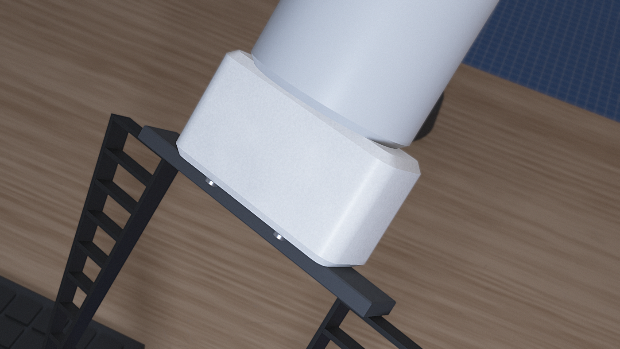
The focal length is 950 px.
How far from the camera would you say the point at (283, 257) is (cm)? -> About 66.9 cm.
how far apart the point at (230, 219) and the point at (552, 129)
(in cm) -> 30.7 cm or so.
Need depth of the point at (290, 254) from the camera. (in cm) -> Depth: 32.2 cm.
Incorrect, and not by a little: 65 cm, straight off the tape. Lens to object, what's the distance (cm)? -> 65 cm, going by the figure you gave.
